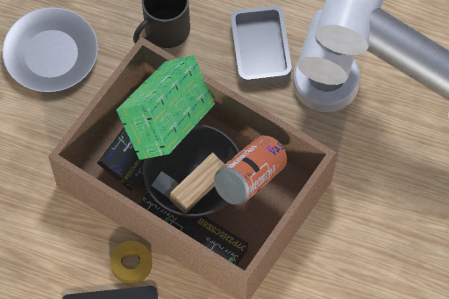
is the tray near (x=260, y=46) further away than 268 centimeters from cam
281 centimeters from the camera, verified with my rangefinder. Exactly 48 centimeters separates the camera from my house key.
yes

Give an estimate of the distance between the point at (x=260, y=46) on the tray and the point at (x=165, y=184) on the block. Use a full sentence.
The Euclidean distance from the point at (x=260, y=46) on the tray to the point at (x=165, y=184) on the block measures 38 centimeters.

